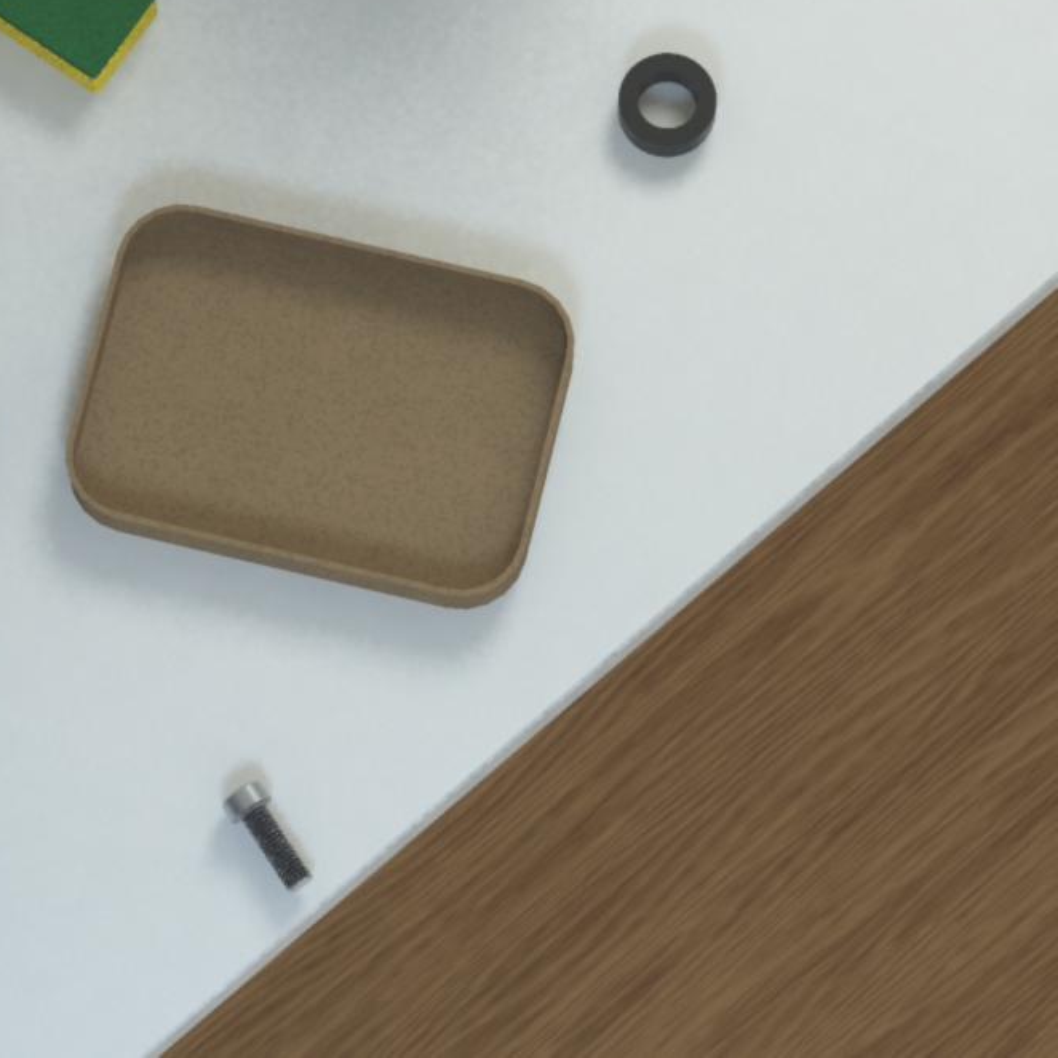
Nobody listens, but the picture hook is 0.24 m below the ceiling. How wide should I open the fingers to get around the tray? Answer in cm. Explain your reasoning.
Depth ≈ 397.2 cm
Edge pixels: (91, 352), (550, 459)
Span in the image = √((550 − 91)² + (459 − 352)²) = 471 px
Focal length ≈ 7480 px
True span = depth × span in the image ÷ focal length = 397.2 × 471 ÷ 7480 = 25.0 cm
